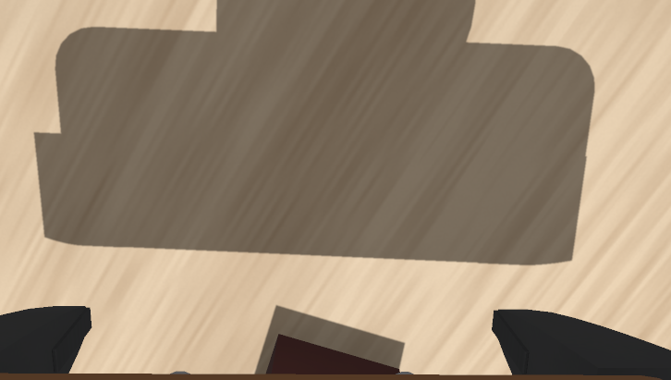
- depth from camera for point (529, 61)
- About 153 millimetres.
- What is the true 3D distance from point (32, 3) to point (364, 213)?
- approx 106 millimetres
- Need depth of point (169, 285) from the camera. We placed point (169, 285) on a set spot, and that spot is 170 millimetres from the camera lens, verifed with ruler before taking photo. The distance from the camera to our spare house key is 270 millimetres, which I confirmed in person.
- Depth: 170 millimetres.
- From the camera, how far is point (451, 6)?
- The camera is 151 millimetres from point (451, 6).
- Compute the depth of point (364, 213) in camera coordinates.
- That's 165 millimetres.
